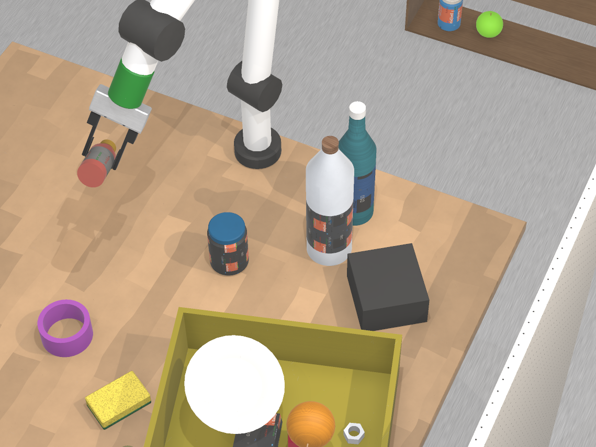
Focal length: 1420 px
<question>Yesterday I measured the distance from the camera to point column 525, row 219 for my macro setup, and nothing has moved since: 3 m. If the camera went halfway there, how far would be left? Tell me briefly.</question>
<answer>It works out to 1.5 m.</answer>
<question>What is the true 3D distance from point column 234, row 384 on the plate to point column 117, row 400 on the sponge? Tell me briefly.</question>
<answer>I get 0.17 m.</answer>
